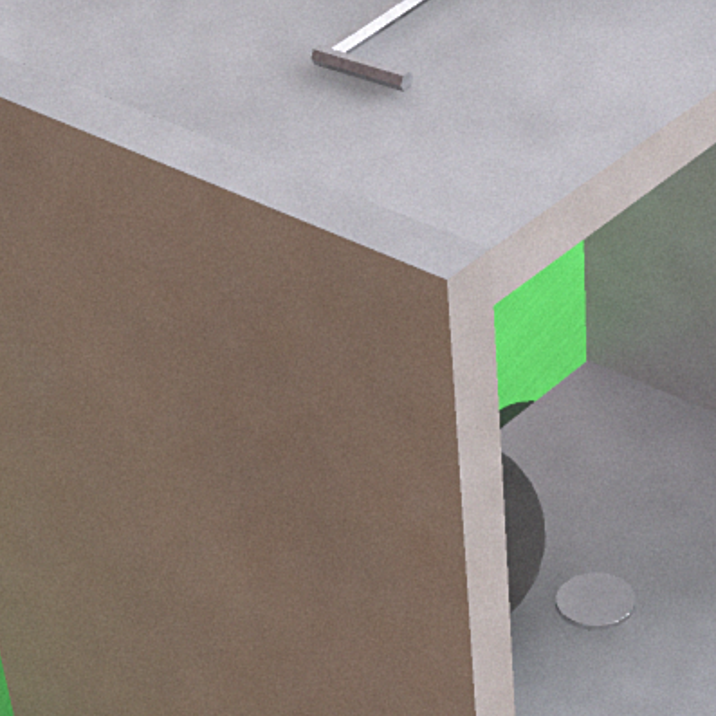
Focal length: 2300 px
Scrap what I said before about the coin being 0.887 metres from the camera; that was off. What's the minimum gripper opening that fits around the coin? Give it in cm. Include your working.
Depth ≈ 65.3 cm
Opposite edges: (556, 600), (635, 600)
Size in pixels = 635 - 556 = 79 px
Physical size = depth × size in pixels / focal length = 65.3 × 79 / 2300 = 2.2 cm
